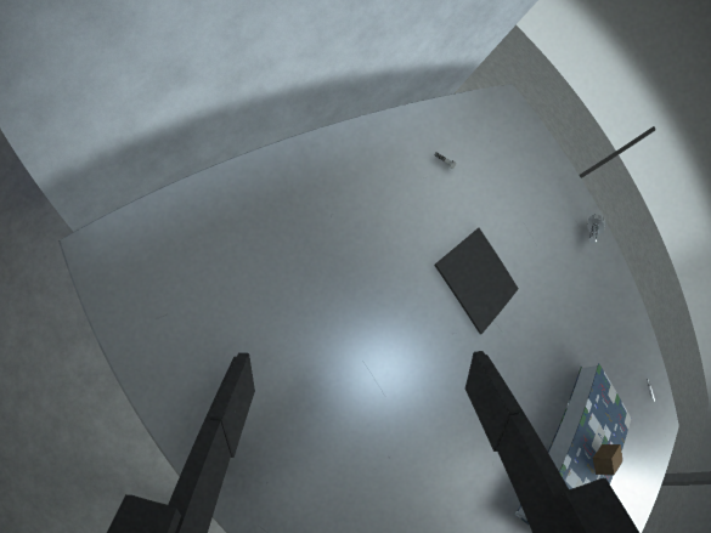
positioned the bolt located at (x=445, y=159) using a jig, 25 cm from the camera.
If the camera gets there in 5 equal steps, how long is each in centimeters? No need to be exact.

5 cm

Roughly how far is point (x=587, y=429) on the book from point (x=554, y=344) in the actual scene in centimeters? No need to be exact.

approximately 8 cm

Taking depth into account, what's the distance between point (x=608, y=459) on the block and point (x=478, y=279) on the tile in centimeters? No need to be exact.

approximately 19 cm

